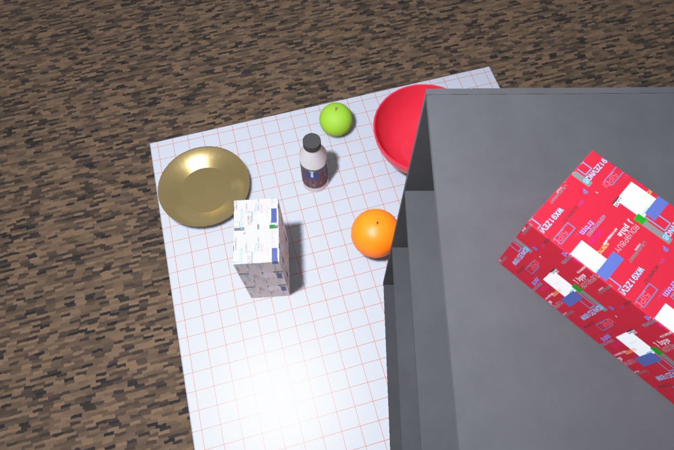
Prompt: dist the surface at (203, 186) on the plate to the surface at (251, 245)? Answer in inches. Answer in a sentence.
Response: I'd say 10.9 in.

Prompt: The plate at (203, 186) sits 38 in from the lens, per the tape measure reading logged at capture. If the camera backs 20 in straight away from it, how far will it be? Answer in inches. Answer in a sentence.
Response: That comes to 58 in.

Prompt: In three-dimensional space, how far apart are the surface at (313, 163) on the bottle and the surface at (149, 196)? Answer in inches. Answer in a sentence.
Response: It comes to 38 in.

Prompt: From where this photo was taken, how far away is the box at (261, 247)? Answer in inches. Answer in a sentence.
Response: That's 29.2 in.

